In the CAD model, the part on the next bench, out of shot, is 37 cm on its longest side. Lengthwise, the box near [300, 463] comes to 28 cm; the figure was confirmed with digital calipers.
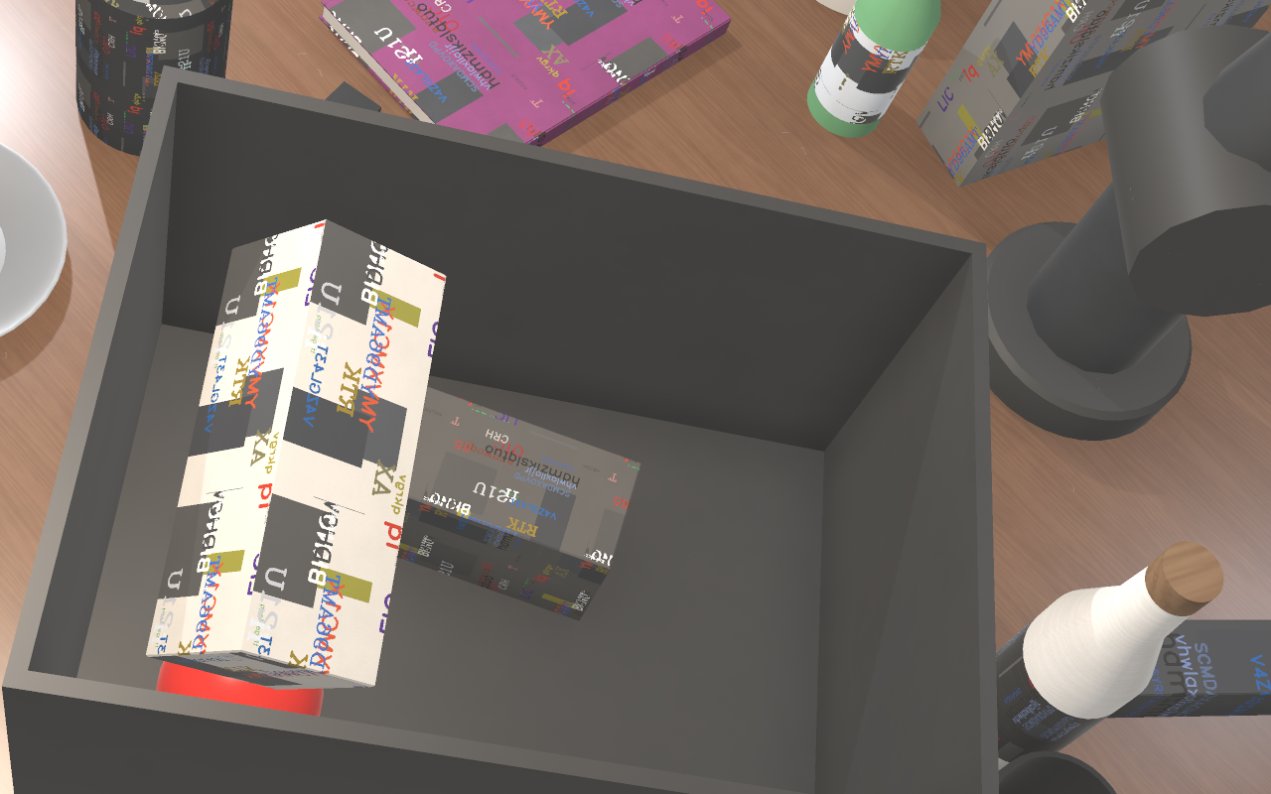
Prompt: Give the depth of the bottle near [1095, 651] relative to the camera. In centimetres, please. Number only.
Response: 121

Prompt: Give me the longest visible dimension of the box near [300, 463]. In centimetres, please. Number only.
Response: 28

